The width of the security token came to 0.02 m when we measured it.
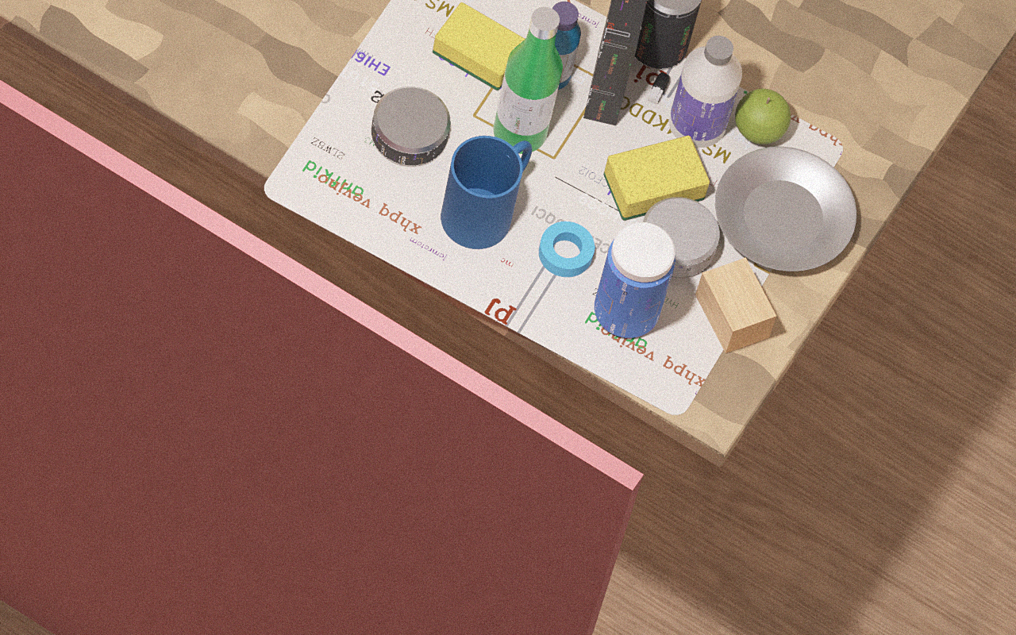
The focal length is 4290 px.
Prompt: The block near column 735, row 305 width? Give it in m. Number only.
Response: 0.07

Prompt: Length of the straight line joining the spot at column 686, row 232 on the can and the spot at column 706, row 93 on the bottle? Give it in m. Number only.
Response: 0.15

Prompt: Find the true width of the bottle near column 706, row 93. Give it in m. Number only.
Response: 0.06

